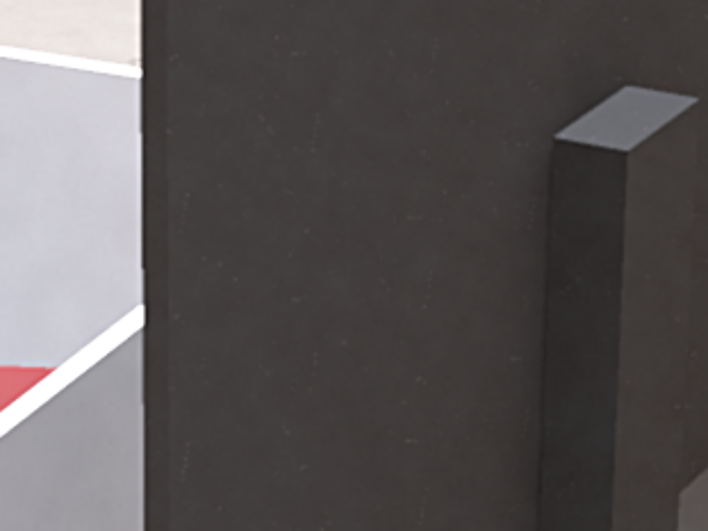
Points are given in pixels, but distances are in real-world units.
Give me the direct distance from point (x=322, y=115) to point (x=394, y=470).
Straight line: 13.5 centimeters.
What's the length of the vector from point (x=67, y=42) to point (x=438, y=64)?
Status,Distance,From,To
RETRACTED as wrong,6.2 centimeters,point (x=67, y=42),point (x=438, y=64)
They're about 315.2 centimeters apart.
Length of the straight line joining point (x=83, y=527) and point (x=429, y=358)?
21.6 centimeters or so.
